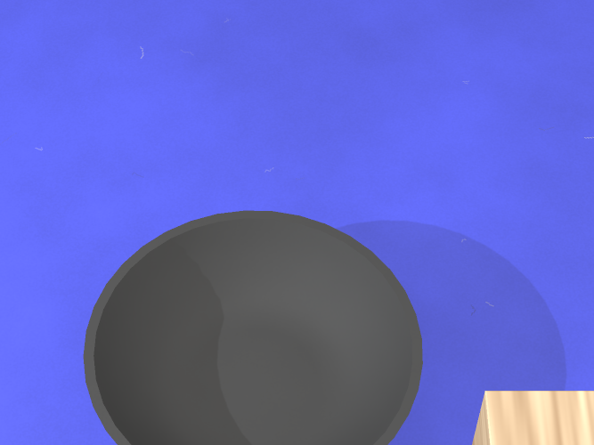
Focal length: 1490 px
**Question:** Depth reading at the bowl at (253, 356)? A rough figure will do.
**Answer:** Its depth is about 45 cm.

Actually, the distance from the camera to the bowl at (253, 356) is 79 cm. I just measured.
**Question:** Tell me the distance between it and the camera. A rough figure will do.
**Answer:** No need to estimate: it's 79 cm.

